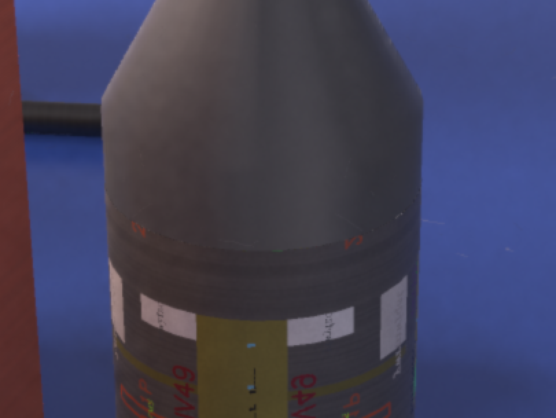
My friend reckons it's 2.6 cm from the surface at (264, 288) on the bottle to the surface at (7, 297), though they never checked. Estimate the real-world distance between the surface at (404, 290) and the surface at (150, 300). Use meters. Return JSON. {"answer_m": 0.05}
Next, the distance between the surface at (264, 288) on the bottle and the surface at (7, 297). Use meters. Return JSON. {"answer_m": 0.048}
